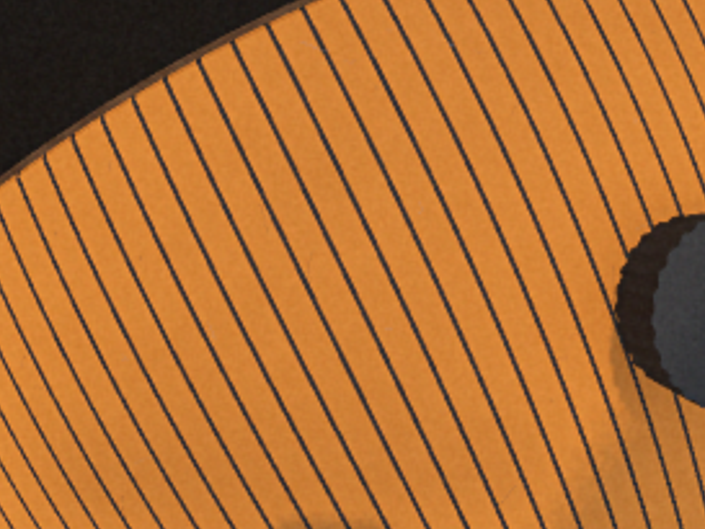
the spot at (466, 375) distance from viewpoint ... 6.5in.
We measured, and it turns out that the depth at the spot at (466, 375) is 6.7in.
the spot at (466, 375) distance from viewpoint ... 6.7in.
